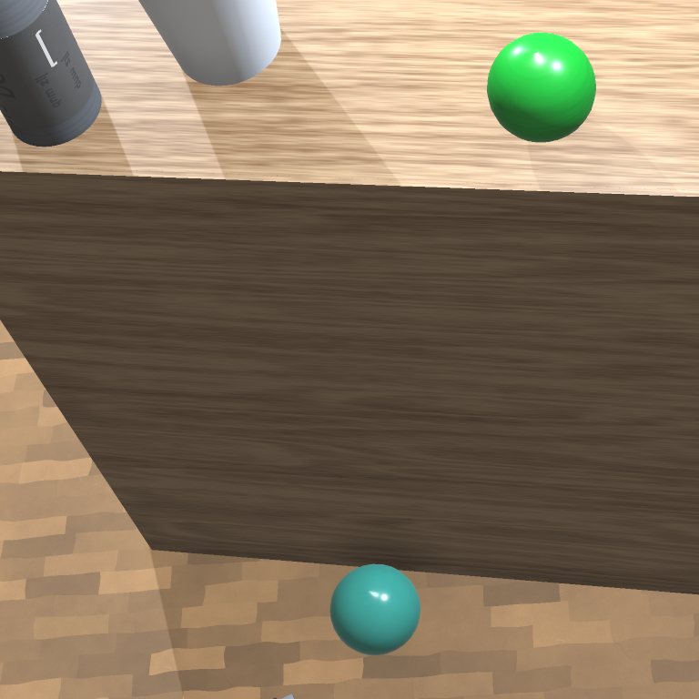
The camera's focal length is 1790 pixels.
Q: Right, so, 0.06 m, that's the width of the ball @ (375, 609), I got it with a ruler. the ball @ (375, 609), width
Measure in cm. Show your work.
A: Physical size ≈ 6.0 cm, as given
Answer: 6.0 cm
